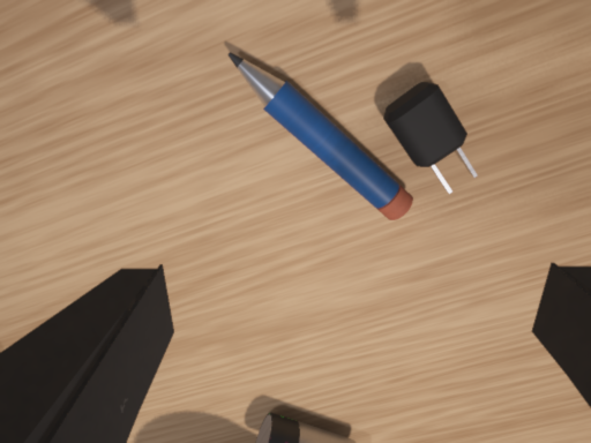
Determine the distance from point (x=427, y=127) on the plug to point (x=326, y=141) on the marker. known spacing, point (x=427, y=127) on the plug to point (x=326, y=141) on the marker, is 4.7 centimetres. Straight line: 4.7 centimetres.
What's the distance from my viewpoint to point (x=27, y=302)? Depth: 25.7 centimetres.
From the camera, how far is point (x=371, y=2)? The camera is 18.1 centimetres from point (x=371, y=2).
